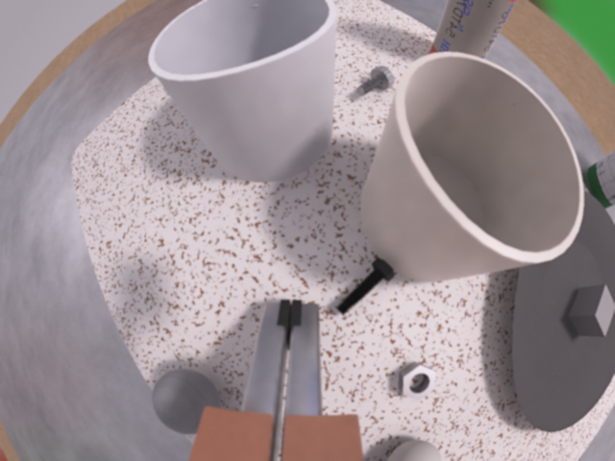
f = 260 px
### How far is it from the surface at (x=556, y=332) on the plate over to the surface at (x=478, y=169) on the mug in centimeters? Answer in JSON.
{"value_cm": 14.1}

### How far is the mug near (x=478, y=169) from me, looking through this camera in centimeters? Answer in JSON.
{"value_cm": 13.5}

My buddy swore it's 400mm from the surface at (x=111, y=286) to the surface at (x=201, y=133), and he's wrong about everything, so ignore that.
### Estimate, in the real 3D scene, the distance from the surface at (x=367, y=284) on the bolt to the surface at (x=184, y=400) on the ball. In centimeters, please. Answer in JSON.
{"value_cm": 11.3}

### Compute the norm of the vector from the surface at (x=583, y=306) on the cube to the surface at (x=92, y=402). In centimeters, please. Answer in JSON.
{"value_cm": 40}

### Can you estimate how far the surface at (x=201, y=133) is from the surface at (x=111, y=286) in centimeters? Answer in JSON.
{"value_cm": 13.2}

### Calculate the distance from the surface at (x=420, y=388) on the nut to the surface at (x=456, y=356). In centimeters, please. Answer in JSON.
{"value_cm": 3.1}

